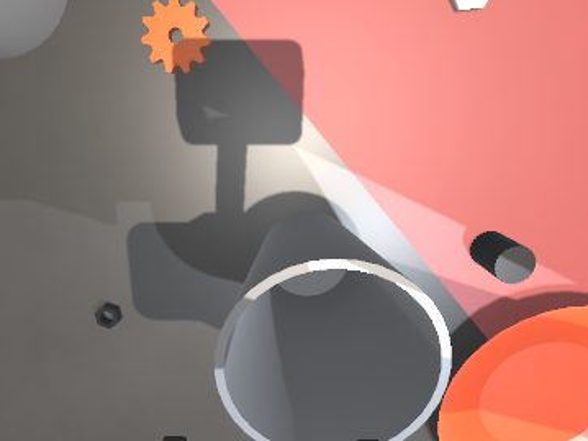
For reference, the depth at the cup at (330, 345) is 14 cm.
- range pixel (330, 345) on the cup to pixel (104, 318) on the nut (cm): 10.1
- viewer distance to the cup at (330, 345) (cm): 14
